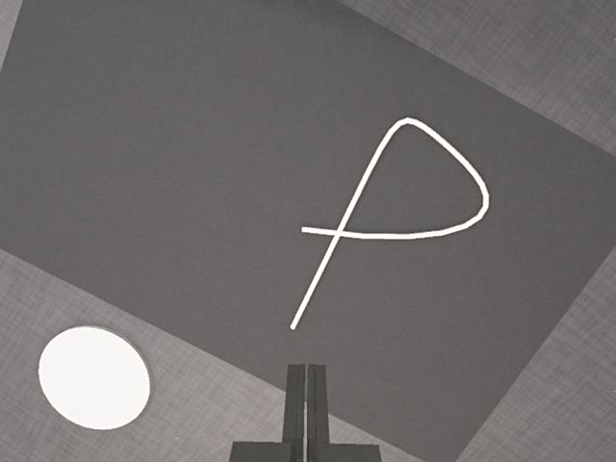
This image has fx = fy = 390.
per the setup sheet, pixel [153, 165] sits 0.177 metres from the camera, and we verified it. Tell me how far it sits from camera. 0.177 metres
